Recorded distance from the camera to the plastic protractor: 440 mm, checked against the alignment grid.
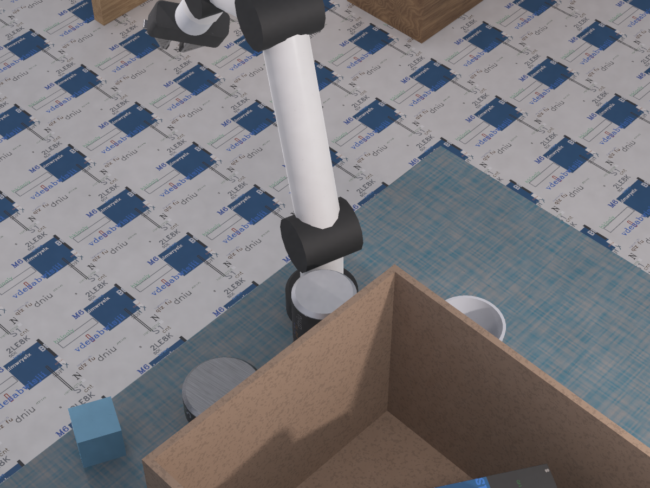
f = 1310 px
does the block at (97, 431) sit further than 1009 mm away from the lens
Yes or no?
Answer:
Yes.
